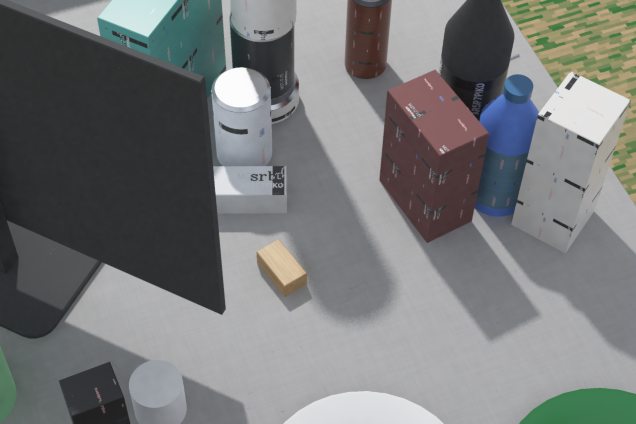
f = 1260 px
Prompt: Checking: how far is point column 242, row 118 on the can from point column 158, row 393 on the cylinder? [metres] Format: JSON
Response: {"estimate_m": 0.33}

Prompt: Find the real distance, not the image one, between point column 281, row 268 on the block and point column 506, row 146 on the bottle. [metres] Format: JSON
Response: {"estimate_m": 0.28}

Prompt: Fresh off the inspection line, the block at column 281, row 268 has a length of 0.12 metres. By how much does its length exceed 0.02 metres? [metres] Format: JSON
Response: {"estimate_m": 0.1}

